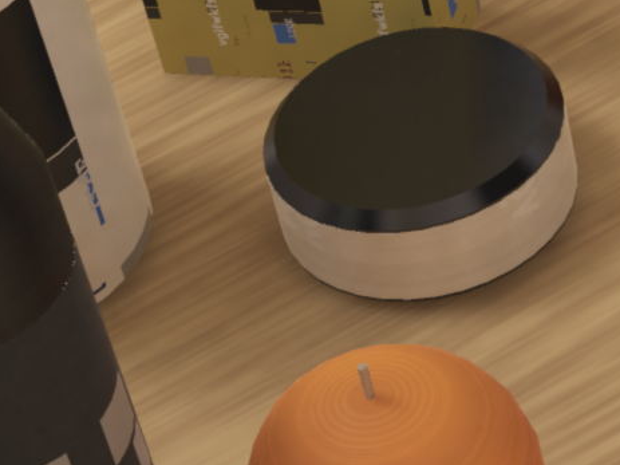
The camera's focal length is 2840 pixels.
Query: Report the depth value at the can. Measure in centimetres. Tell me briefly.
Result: Maybe 78 cm.
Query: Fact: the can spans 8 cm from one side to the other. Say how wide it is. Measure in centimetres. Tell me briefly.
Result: Based on your figure, 8 cm.
